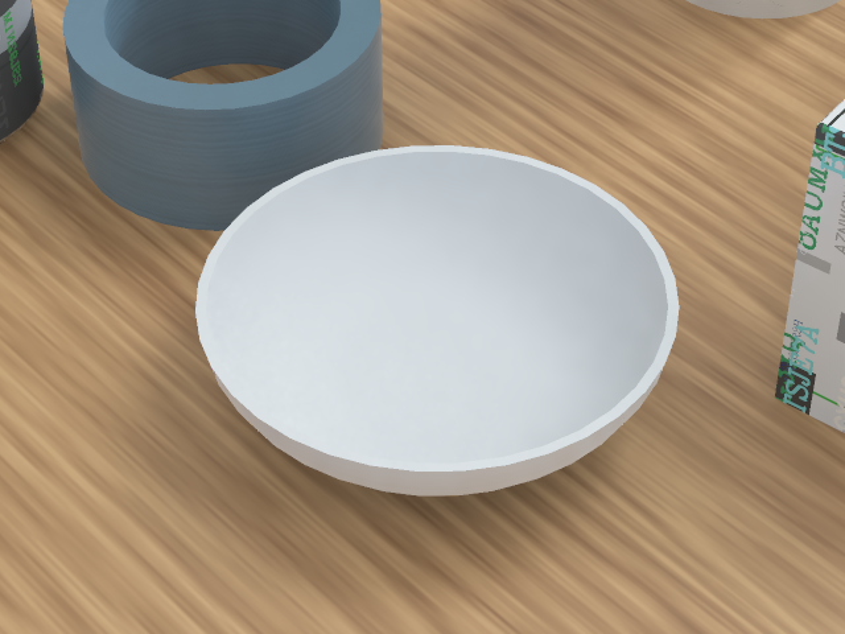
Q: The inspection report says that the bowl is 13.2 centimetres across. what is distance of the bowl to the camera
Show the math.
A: True size ≈ 13.2 cm (given)
Opposite edges: (197, 320), (676, 320)
Apparent size = 676 - 197 = 479 px
Focal length ≈ 2130 px
Depth = focal length · true size / apparent size = 2130 · 13.2 / 479 = 58.7 cm
